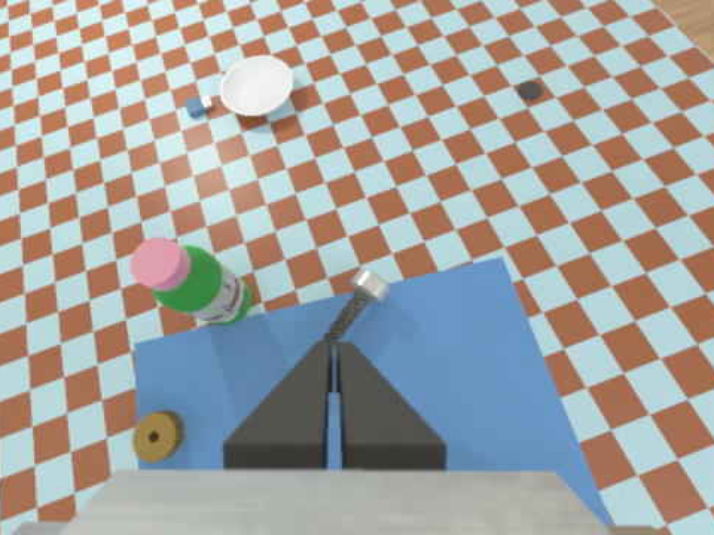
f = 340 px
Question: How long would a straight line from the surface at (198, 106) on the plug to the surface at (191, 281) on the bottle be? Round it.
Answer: Roughly 24 centimeters.

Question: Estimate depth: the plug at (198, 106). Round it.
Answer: Roughly 35 centimeters.

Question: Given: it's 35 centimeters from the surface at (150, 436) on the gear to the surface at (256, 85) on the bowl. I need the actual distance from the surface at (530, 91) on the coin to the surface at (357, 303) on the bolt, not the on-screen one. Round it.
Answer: Roughly 28 centimeters.

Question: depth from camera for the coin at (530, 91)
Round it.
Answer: Roughly 35 centimeters.

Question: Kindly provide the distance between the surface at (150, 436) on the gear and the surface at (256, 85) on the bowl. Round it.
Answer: 35 centimeters.

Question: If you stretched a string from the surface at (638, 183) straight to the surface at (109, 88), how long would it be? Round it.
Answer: Roughly 55 centimeters.

